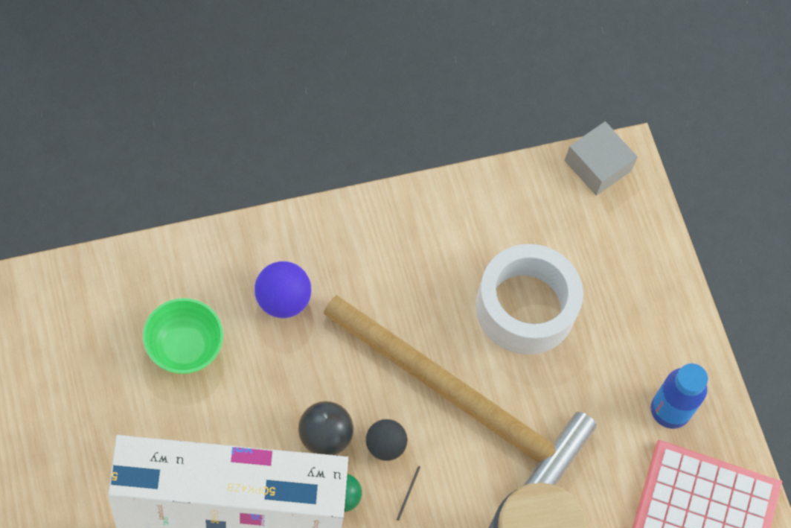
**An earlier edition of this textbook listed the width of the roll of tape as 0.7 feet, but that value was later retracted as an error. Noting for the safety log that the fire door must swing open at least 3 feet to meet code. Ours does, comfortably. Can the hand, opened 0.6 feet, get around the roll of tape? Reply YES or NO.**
YES

